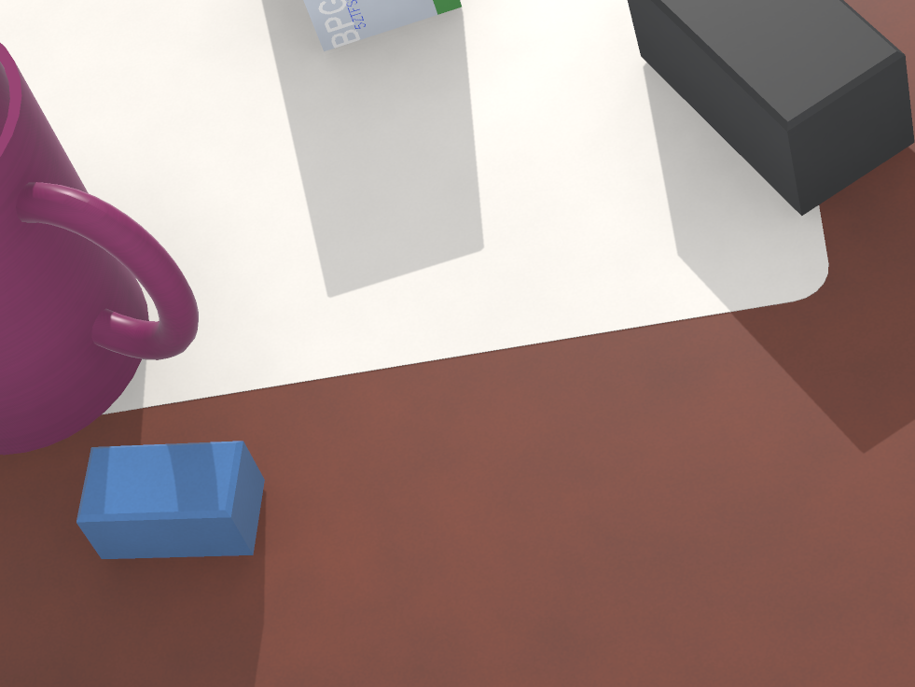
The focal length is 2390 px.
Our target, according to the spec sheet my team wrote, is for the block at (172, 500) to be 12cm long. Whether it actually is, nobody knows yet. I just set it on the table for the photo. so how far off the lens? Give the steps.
True size: about 4.5 cm
Edges: (81, 502), (261, 497)
Size in pixels = sqrt((261 - 81)^2 + (502 - 497)^2) = 180 px
Depth = focal length * true size / size in pixels = 2390 * 4.5 / 180 = 59.8 cm
